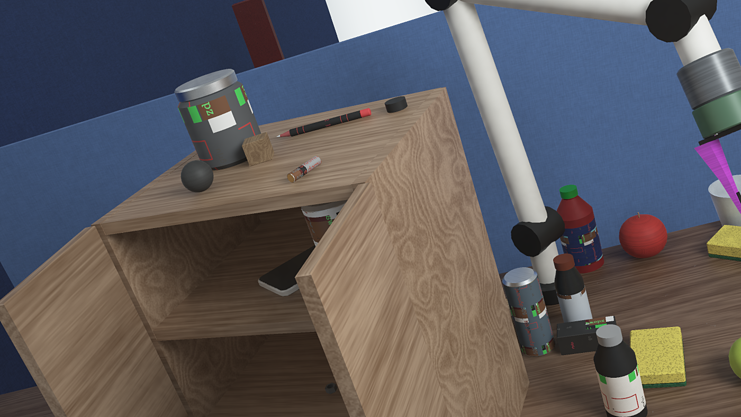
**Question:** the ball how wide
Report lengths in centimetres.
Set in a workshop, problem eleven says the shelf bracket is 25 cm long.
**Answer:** 3.5

